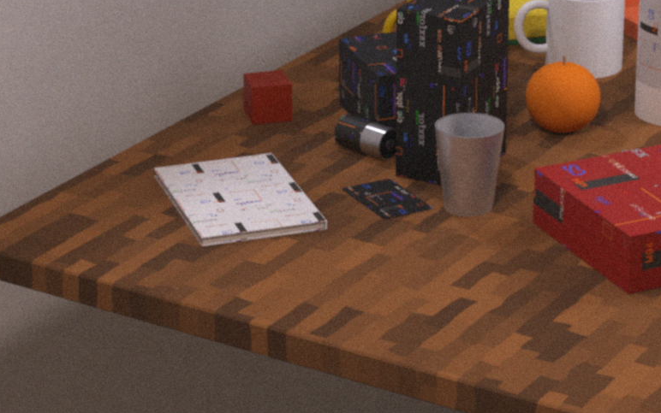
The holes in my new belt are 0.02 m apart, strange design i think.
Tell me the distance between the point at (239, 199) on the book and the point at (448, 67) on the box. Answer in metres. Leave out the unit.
0.24
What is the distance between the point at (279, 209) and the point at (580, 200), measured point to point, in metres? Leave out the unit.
0.3
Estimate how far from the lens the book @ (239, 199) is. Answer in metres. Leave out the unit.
2.35
